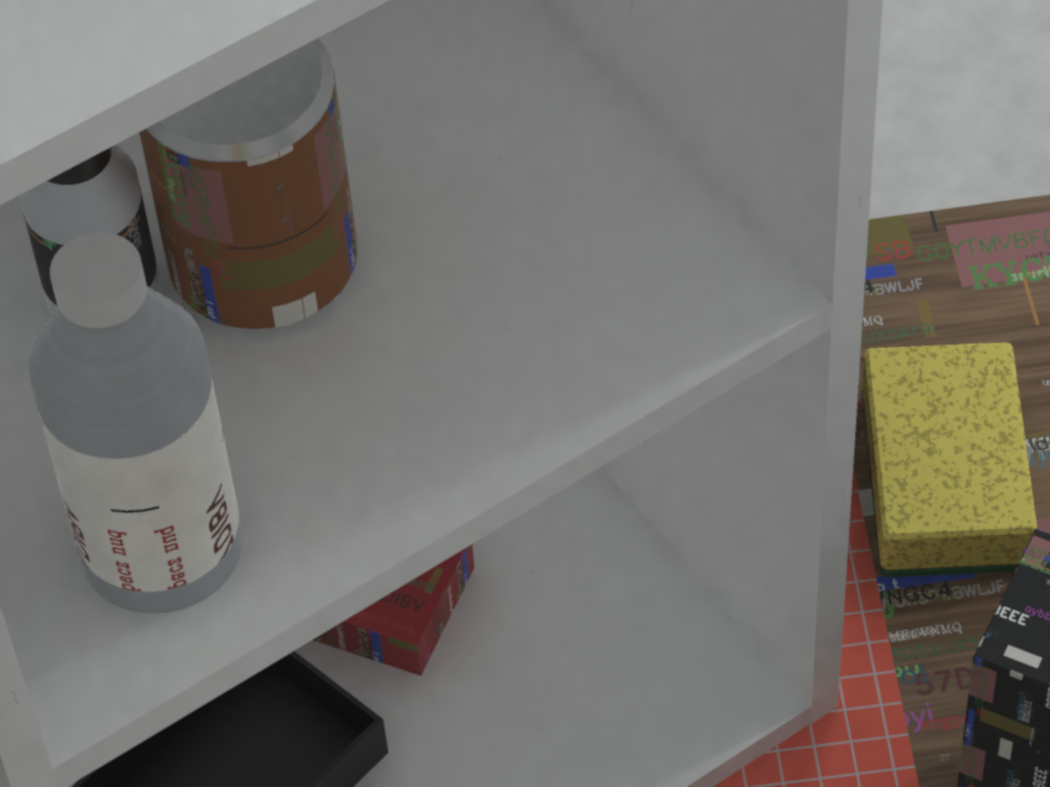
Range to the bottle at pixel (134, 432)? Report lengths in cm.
approximately 113.5 cm
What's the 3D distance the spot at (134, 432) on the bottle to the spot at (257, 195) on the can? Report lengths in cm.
approximately 13.2 cm
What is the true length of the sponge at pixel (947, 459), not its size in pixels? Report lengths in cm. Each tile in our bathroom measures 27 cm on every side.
approximately 11.6 cm
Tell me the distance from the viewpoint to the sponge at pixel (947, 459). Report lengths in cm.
approximately 161.2 cm
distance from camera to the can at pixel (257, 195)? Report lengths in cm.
approximately 123.1 cm
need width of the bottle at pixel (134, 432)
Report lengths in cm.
approximately 5.9 cm
